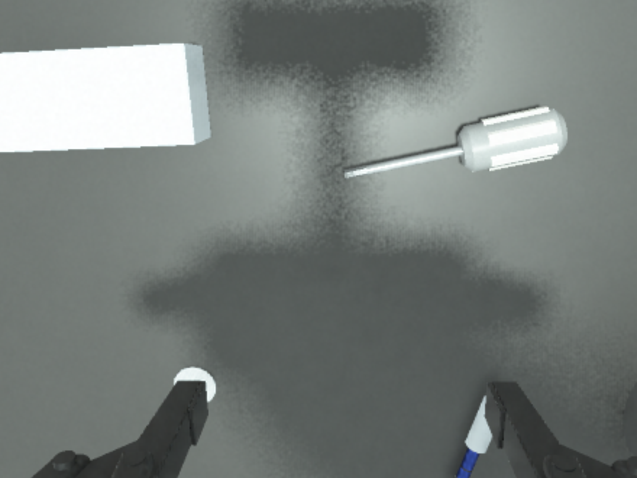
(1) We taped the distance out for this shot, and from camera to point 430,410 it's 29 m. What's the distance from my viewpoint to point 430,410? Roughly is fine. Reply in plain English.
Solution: About 29 cm, going by the photo. Is 29 m a typo?
